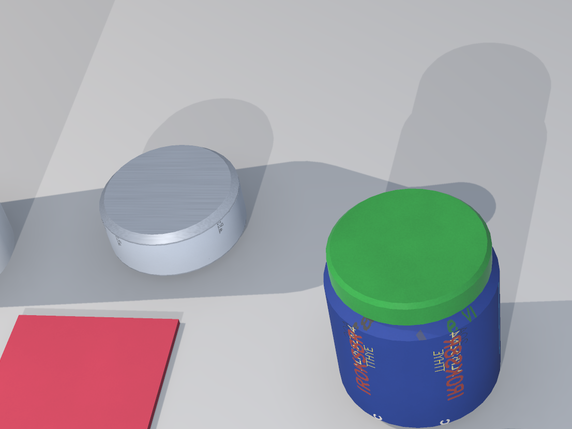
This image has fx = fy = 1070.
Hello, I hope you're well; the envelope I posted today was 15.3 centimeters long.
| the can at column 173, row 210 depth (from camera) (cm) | 62.4 |
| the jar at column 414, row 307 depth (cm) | 47 |
